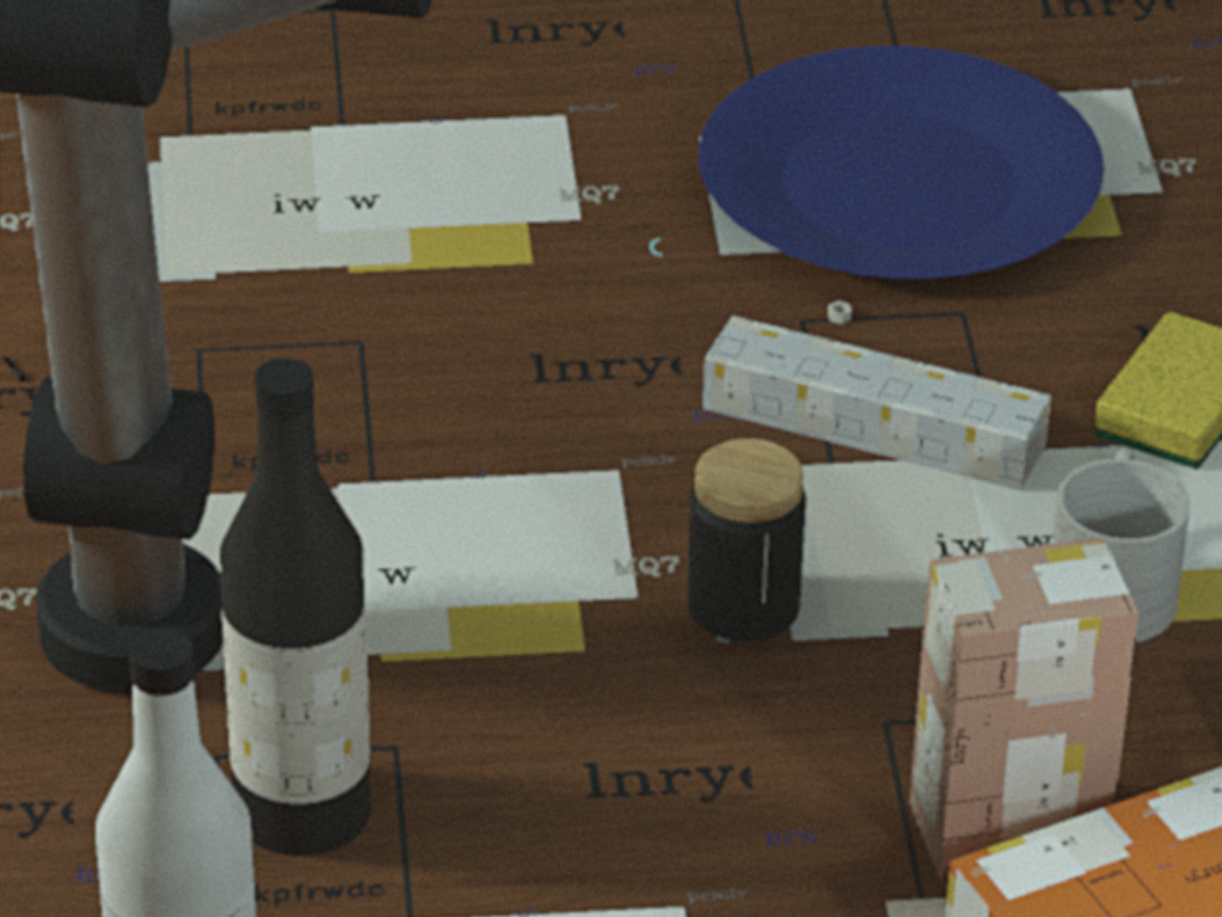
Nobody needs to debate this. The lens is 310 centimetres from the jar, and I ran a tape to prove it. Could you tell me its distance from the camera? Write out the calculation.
Depth ≈ 310.0 cm (given)
There's nothing to calculate: the depth is 310.0 cm.
